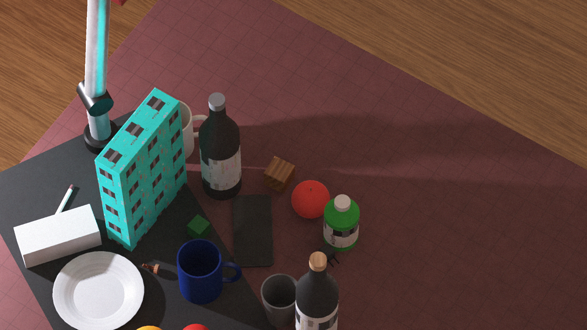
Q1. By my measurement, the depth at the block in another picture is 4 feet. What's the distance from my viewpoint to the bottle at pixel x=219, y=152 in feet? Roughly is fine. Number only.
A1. 11

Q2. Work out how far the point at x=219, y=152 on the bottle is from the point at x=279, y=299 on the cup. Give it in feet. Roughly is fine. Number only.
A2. 1

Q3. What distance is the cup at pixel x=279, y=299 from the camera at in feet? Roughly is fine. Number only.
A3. 11

